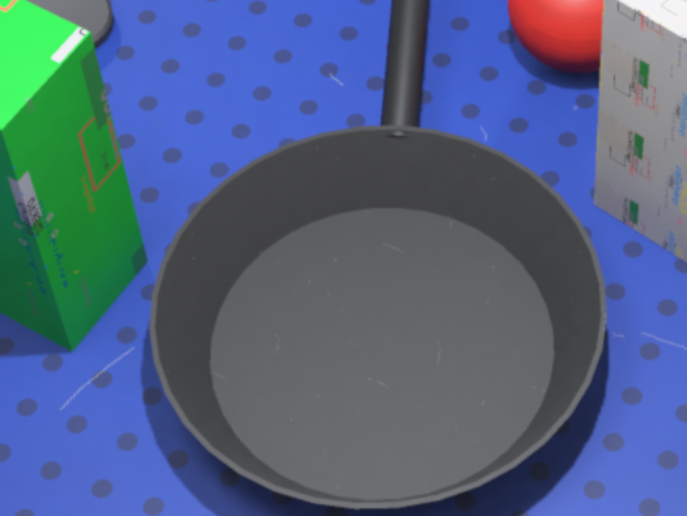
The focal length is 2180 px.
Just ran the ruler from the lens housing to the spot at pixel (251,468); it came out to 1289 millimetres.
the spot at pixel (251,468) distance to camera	1289 millimetres
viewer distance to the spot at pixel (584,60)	1443 millimetres
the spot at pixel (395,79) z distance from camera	1422 millimetres
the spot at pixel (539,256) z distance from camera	1382 millimetres
